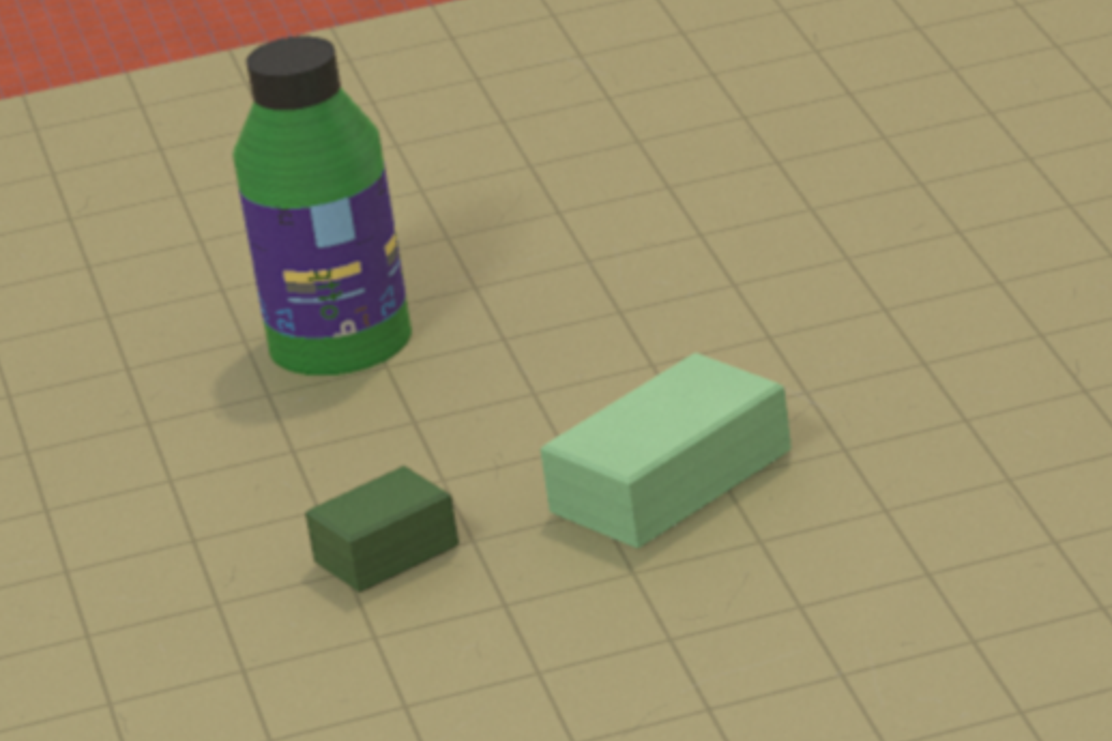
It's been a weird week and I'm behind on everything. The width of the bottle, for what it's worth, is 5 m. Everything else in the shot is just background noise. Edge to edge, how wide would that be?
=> It looks closer to 5 cm, so I'd double-check that 5 m.
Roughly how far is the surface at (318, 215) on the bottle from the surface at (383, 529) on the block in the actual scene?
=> 14 cm
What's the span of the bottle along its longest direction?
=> 12 cm
